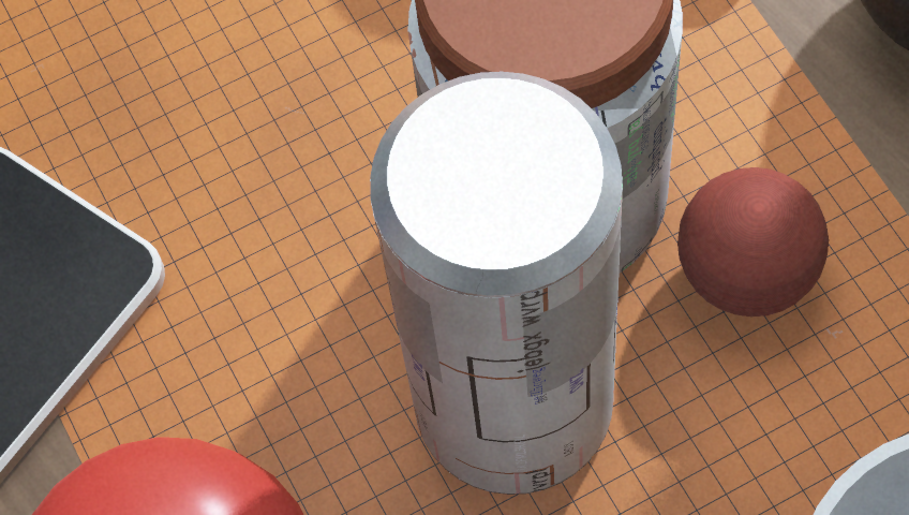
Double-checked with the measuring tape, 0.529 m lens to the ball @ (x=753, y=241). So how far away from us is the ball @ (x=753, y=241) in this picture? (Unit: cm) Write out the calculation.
Depth ~ 52.9 cm, as given
Answer: 52.9 cm
